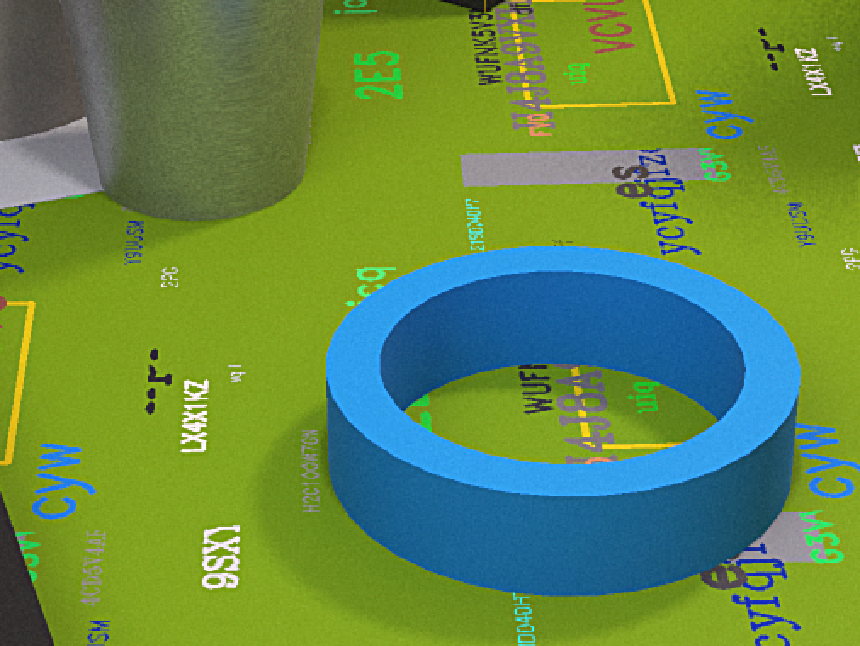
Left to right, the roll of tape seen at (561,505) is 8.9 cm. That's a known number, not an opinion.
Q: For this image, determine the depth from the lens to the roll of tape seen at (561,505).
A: Depth: 49.6 cm.
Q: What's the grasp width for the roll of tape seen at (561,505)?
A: The stated value is 8.9 cm.
